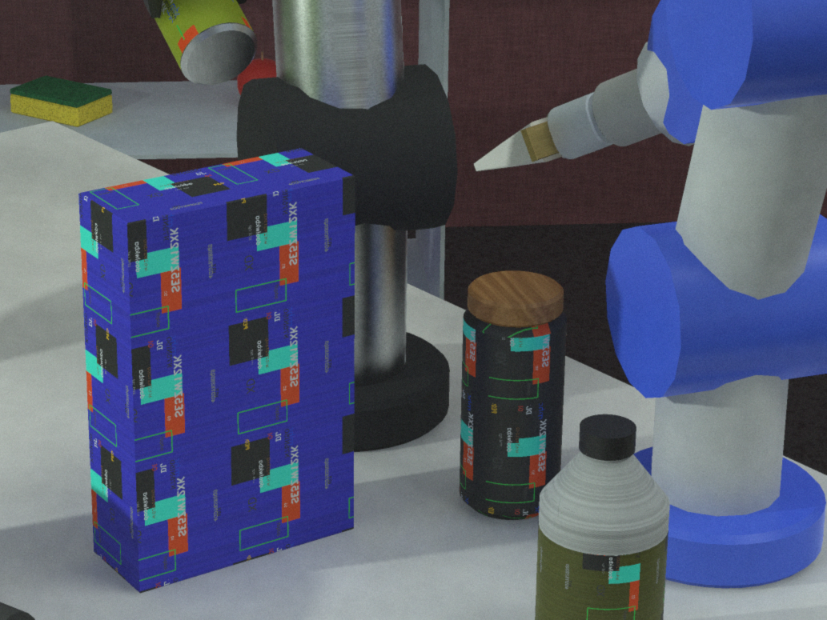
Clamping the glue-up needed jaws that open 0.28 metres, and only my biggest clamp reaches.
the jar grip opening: 0.06 metres
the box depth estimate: 1.33 metres
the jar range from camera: 1.4 metres
